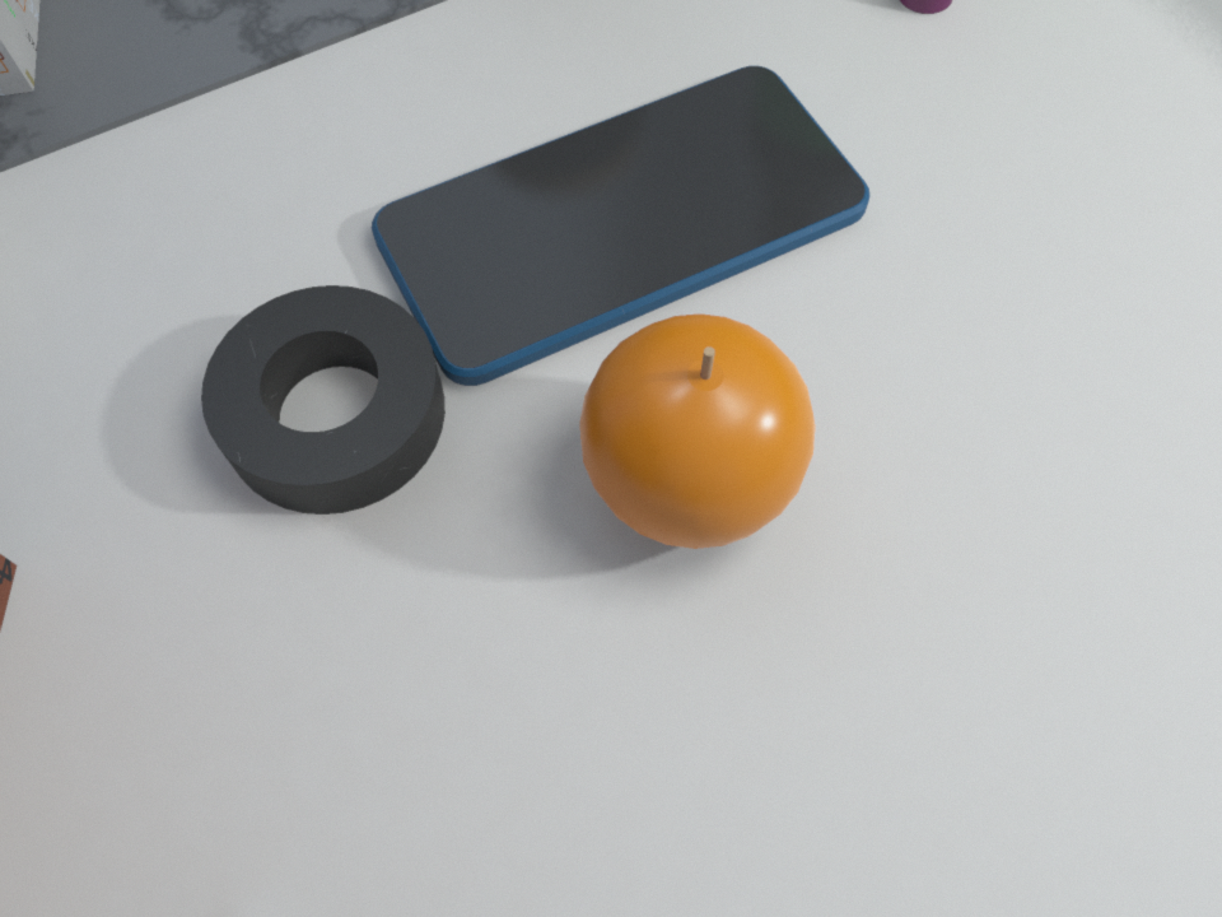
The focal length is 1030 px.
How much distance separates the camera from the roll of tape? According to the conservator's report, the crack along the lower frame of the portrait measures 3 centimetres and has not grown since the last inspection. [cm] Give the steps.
True size ~ 6.1 cm
Endpoints: (213, 437), (435, 363)
Size in pixels = sqrt((435 - 213)**2 + (437 - 363)**2) = 234 px
Depth = focal length * true size / size in pixels = 1030 * 6.1 / 234 = 26.9 cm
